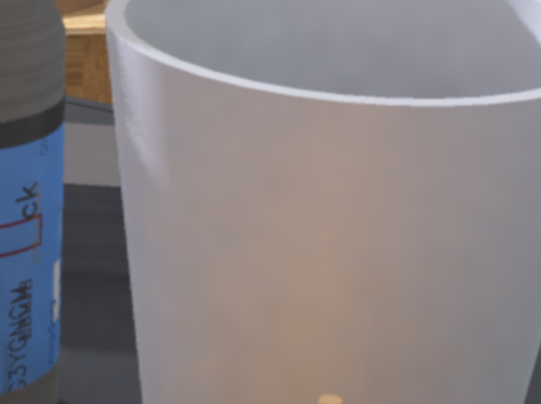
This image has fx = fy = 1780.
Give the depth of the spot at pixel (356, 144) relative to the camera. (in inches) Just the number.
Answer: 9.8
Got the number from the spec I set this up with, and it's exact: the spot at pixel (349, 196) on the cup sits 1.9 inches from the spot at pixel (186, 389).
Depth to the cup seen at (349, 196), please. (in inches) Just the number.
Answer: 9.9
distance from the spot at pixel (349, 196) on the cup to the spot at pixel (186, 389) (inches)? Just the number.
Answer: 1.9
